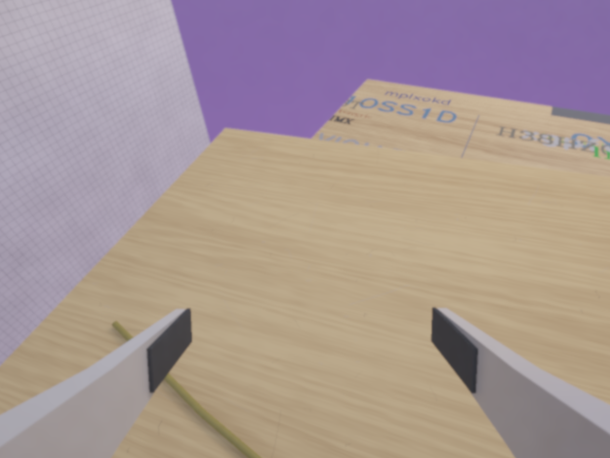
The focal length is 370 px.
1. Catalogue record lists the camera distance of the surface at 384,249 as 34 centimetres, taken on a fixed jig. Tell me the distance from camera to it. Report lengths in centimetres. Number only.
34
